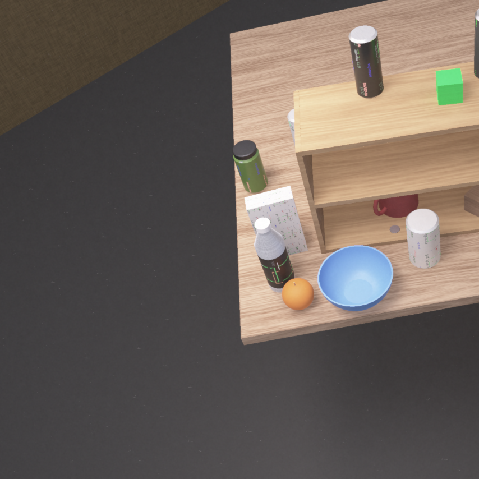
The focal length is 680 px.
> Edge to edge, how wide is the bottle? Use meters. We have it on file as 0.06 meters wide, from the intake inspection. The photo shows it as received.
0.06 meters
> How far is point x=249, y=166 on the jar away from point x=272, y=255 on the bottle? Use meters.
0.32 meters
